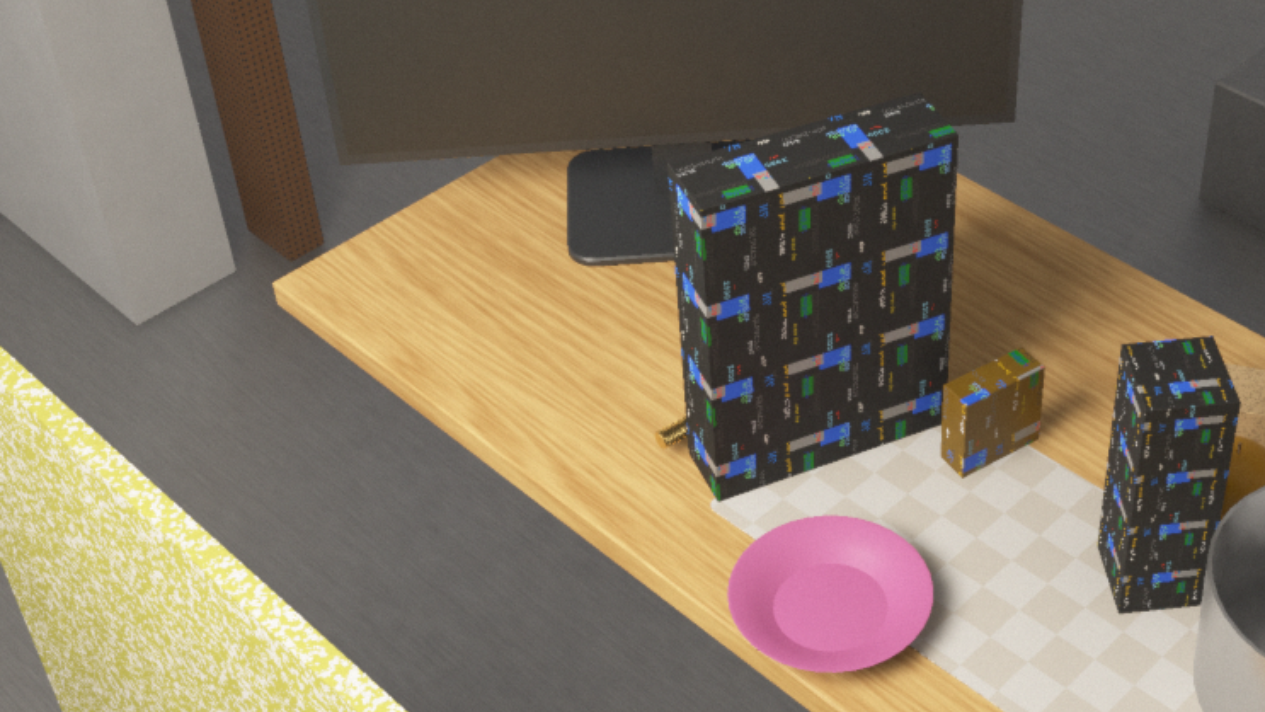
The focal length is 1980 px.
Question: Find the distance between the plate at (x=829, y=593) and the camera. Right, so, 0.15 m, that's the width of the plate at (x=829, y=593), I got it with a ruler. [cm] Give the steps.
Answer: Real size = 15.0 cm, as given
Edge pixels: (727, 594), (932, 594)
Size in pixels = 932 − 727 = 205 px
Depth = focal length × real size / size in pixels = 1980 × 15.0 / 205 = 144.9 cm
